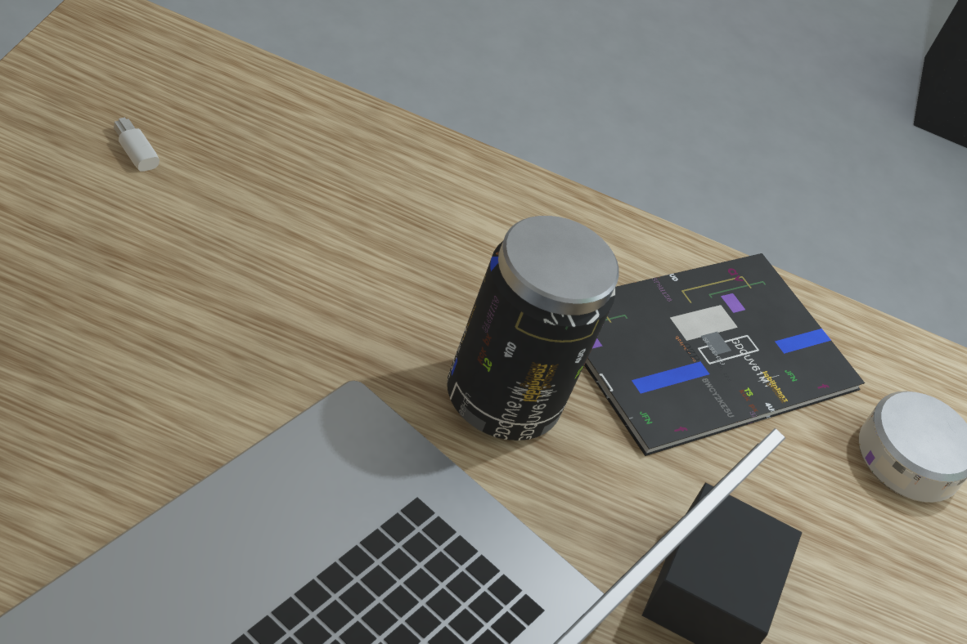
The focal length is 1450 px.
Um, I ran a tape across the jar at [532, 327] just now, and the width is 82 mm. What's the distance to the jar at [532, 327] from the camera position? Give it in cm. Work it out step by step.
Real span ≈ 8.2 cm, as given
Edge pixels: (474, 306), (591, 350)
Span in the image = √((591 - 474)² + (350 - 306)²) = 125 px
Distance = focal length · real span / span in the image = 1450 · 8.2 / 125 = 95.1 cm
